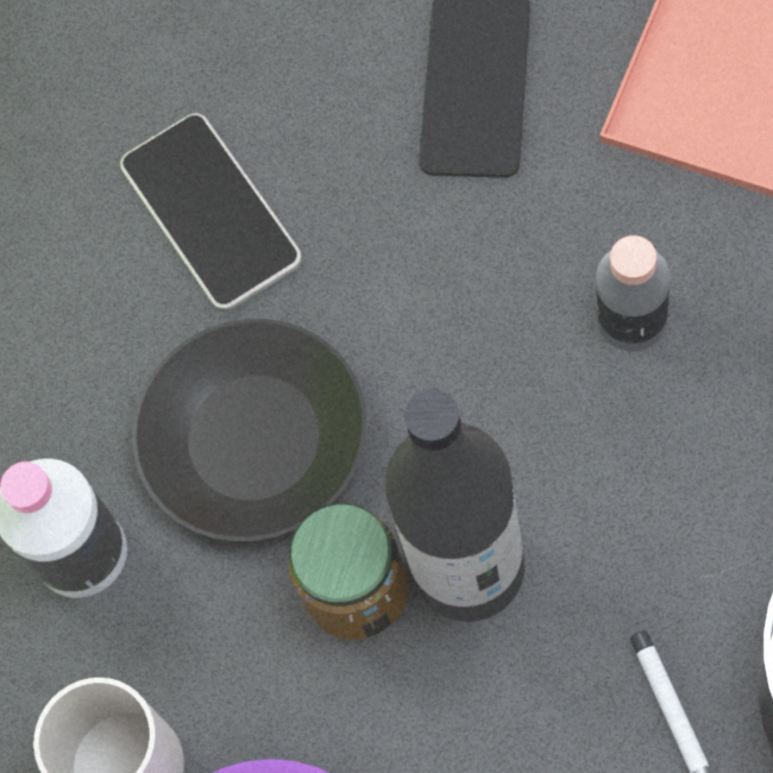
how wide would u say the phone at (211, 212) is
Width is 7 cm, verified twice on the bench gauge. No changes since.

7 cm.

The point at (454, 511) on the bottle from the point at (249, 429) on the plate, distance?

About 28 cm.

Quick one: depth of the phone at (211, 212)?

About 145 cm.

